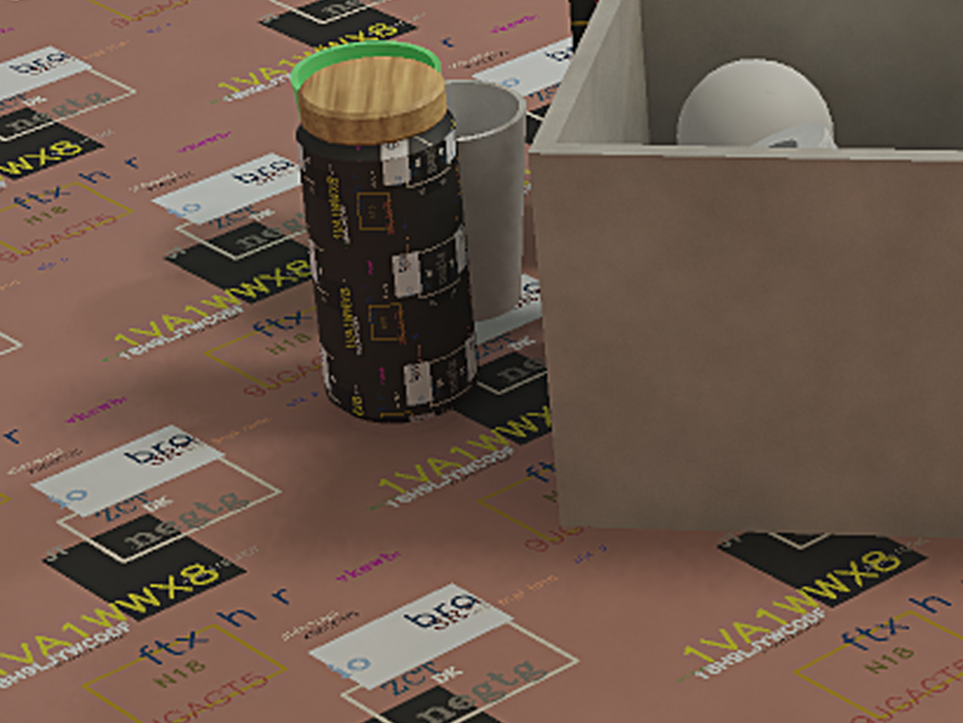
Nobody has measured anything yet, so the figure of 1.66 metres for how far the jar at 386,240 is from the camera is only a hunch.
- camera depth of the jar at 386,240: 1.77 metres
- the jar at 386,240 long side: 0.16 metres
